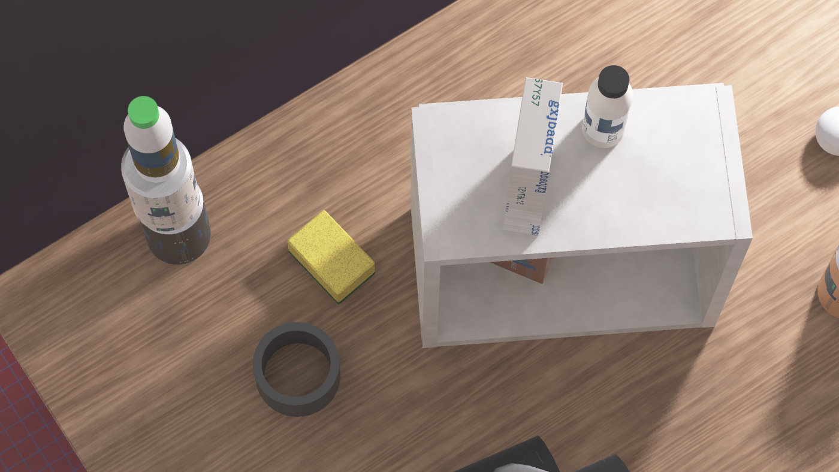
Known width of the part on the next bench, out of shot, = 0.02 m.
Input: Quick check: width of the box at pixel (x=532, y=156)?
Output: 0.04 m
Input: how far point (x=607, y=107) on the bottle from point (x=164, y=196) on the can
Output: 0.49 m
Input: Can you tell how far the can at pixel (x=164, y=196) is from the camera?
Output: 2.35 m
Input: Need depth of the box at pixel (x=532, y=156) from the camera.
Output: 2.09 m
